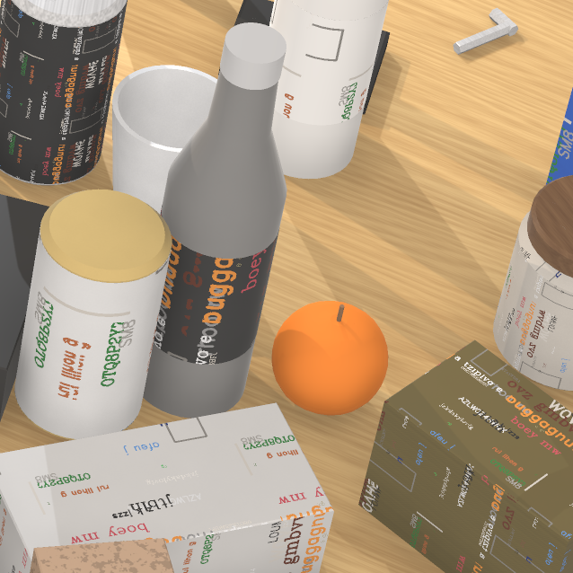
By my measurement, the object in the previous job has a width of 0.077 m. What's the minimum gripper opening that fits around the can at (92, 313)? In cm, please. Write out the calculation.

Depth ≈ 207.4 cm
Edges: (28, 304), (155, 325)
Span in pixels = √((155 - 28)² + (325 - 304)²) = 129 px
Focal length ≈ 4140 px
True span = depth · span in pixels / focal length = 207.4 · 129 / 4140 = 6.5 cm
